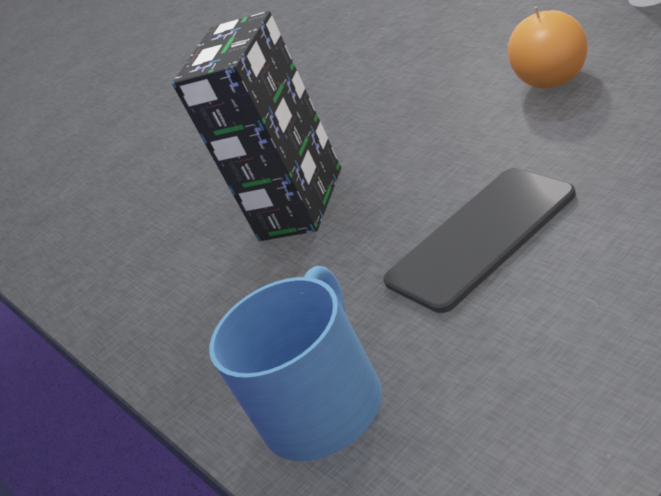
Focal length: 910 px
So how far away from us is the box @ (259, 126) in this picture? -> Approximately 72.7 cm.
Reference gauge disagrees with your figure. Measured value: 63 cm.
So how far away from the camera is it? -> 63 cm.
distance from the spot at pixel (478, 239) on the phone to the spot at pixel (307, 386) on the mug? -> Approximately 17.5 cm.
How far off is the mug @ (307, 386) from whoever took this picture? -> Approximately 47.3 cm.
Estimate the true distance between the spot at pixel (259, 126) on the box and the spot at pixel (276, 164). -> Approximately 3.2 cm.
